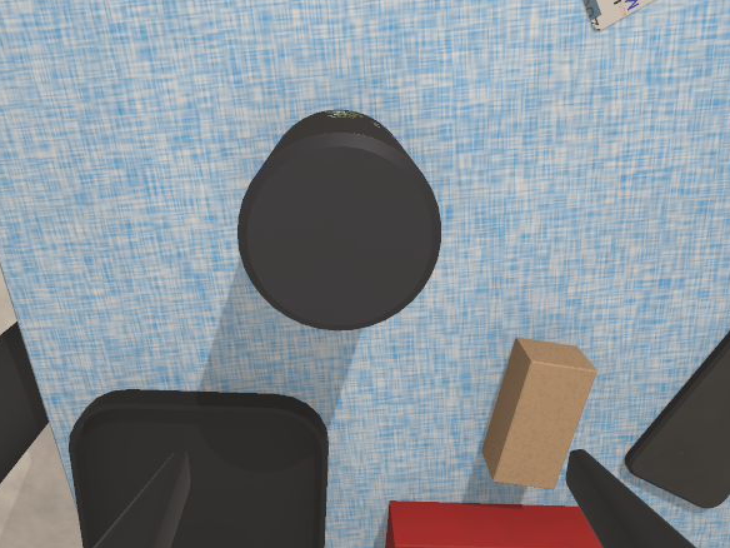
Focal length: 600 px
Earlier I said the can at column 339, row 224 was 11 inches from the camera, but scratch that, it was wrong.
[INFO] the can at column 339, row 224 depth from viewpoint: 8.4 inches
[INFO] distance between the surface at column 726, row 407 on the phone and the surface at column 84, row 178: 15.3 inches
